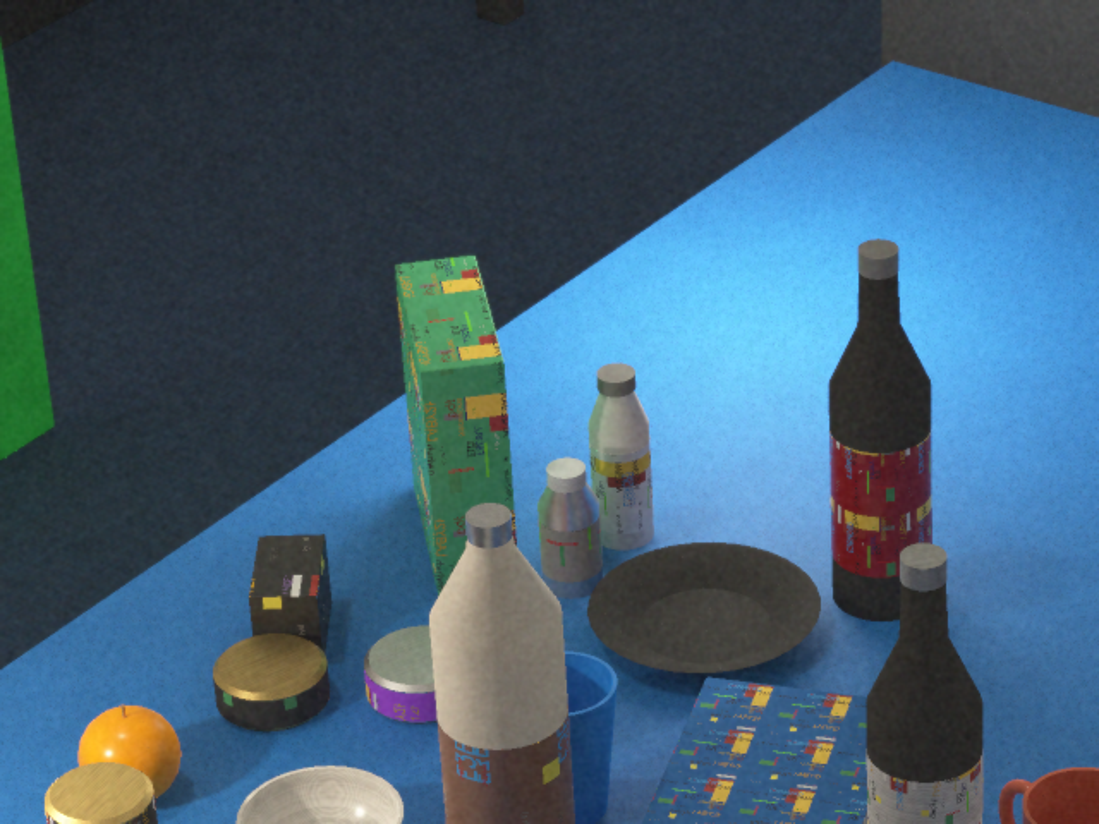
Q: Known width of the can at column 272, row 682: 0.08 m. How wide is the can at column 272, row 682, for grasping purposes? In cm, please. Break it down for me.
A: True size = 8.0 cm (as stated)
So the width is 8.0 cm.
